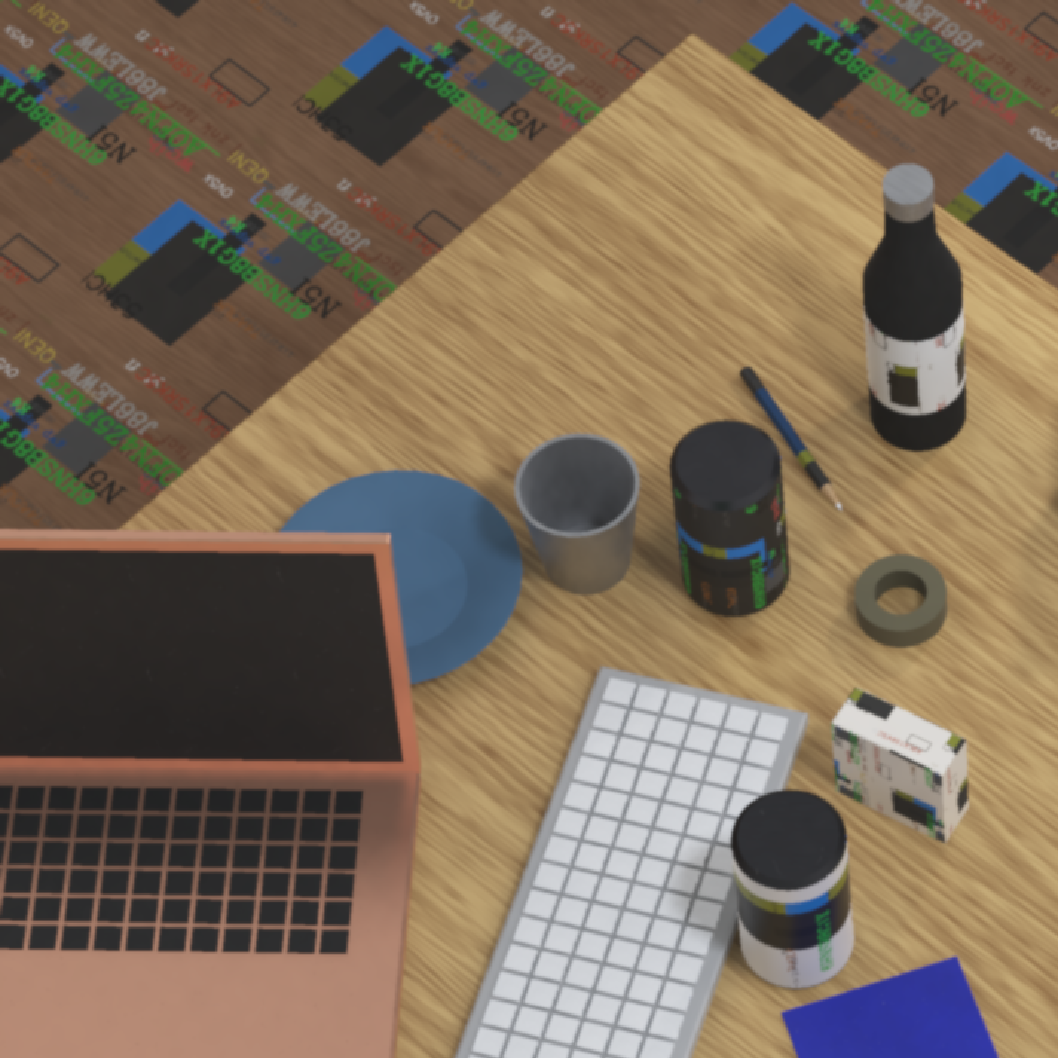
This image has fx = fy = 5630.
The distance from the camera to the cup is 3.43 m.
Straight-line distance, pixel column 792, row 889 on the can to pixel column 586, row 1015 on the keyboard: 0.16 m.
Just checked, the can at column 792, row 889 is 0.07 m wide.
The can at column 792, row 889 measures 0.07 m across.
